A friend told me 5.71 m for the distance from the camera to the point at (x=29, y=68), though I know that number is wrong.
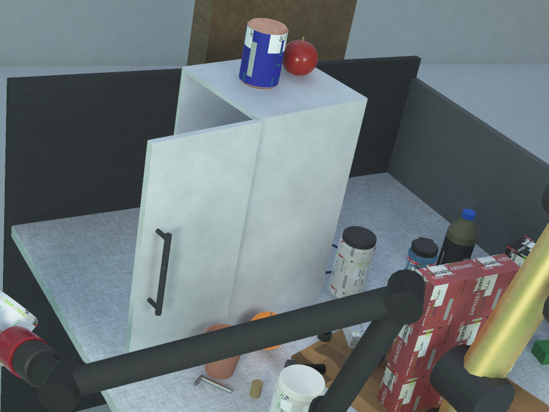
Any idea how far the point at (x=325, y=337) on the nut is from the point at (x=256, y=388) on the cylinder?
Approximately 0.23 m.

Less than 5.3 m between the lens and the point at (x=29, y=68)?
Yes

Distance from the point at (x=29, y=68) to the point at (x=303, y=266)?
Roughly 2.77 m.

